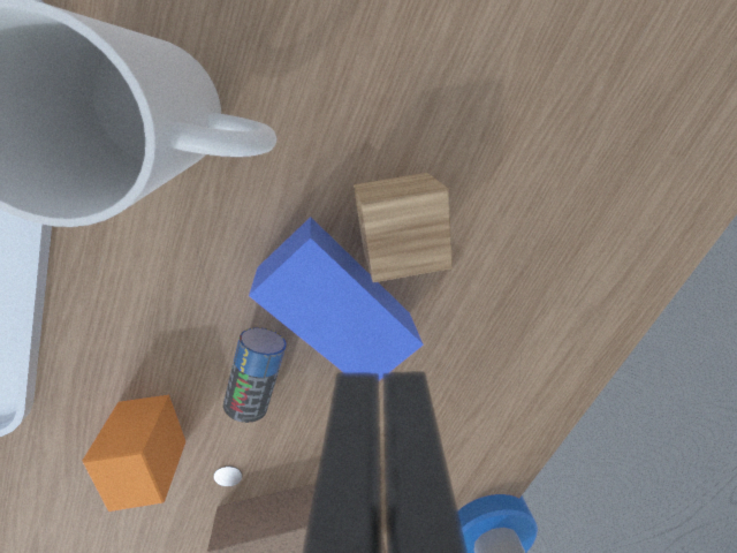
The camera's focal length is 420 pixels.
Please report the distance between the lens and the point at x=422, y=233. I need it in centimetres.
23.9 cm
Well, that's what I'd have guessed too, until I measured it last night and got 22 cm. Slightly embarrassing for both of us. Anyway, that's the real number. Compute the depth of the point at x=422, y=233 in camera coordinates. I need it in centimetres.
22 cm
